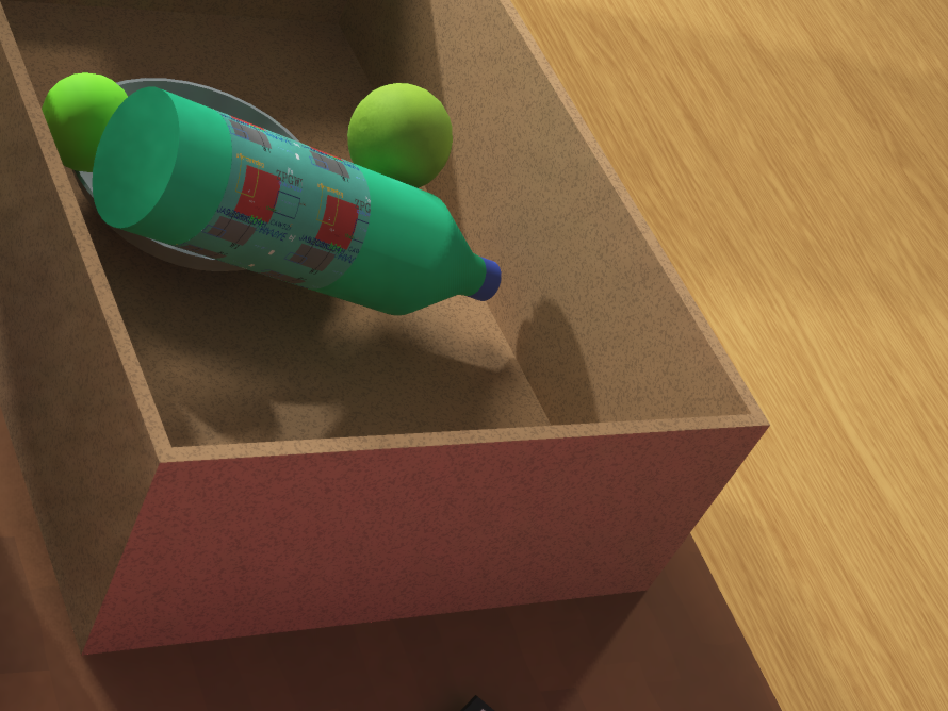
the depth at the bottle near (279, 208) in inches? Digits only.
45.2
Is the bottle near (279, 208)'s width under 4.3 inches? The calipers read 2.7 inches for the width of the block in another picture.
yep
